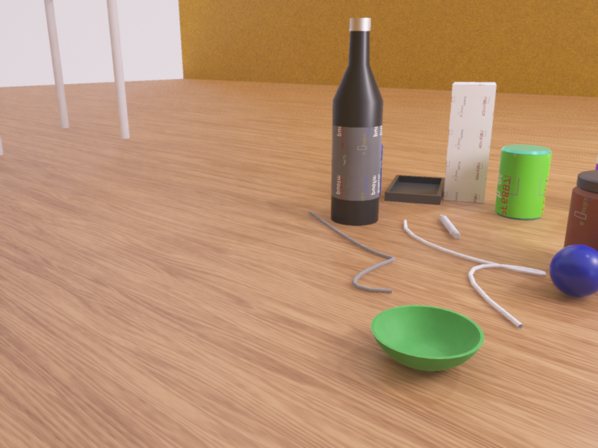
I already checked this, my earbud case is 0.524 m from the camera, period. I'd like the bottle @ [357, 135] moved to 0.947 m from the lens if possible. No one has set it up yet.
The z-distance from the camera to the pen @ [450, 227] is 0.8 m.
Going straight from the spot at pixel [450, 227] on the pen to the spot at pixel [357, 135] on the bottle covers 0.191 m.
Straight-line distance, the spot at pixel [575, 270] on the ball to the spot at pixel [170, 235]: 0.529 m.
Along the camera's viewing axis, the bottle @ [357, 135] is 0.797 m out.
